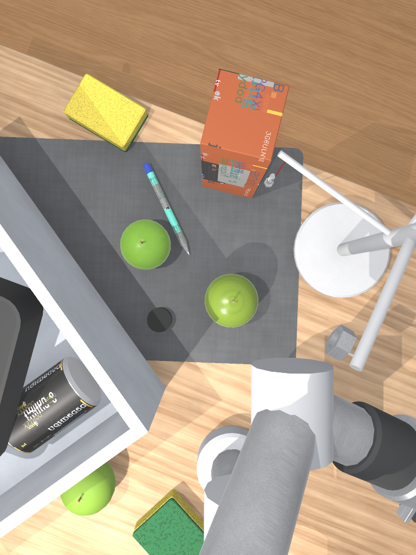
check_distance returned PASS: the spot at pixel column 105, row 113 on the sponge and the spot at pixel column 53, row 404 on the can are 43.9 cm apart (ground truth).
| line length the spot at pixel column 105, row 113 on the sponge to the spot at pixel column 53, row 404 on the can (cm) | 43.9 |
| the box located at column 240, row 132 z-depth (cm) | 46.4 |
